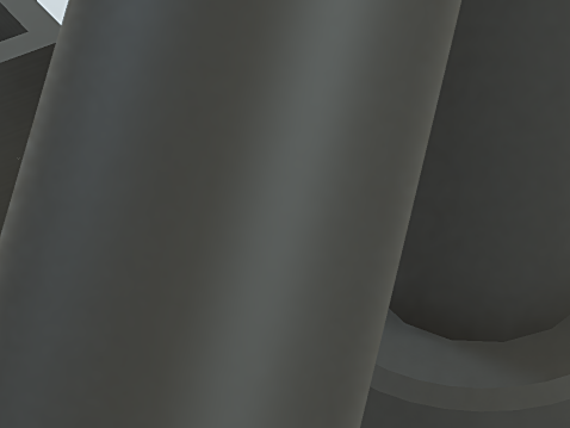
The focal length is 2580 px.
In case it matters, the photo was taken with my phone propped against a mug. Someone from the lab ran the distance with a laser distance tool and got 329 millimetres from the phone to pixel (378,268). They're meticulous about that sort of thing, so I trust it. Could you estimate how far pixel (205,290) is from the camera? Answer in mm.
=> 312
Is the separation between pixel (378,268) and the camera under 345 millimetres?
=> yes
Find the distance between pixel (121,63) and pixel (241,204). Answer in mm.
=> 25
